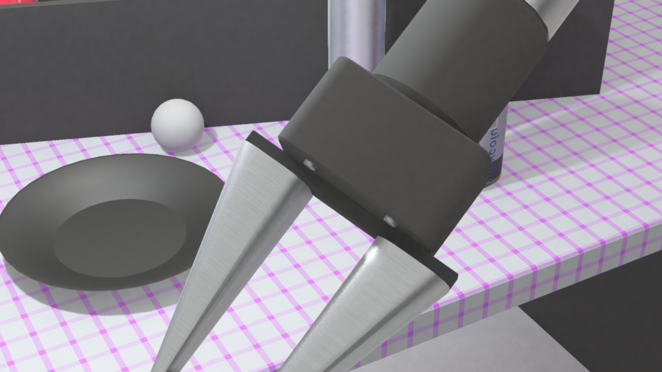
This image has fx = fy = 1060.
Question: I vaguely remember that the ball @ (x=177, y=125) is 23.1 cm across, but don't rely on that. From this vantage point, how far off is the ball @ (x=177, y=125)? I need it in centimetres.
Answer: 83.7 cm

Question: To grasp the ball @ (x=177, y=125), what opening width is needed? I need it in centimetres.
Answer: 4.1 cm

